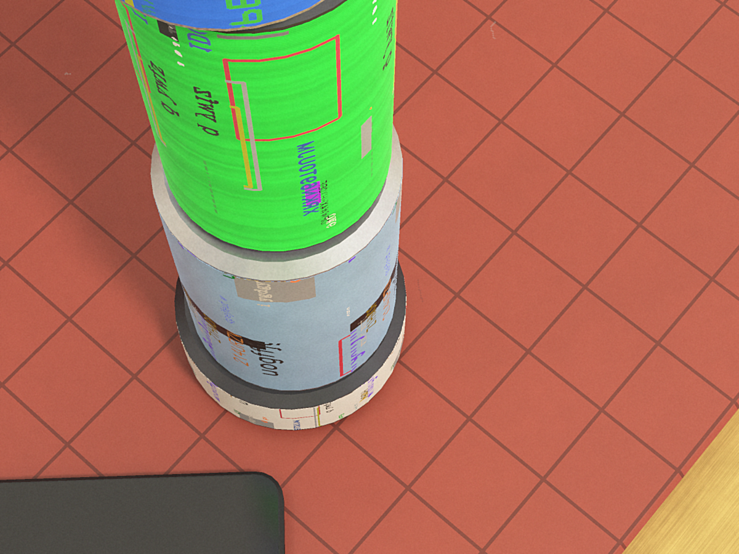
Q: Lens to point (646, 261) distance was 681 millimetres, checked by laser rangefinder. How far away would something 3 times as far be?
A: 2043 millimetres
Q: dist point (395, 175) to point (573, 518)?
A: 211 millimetres
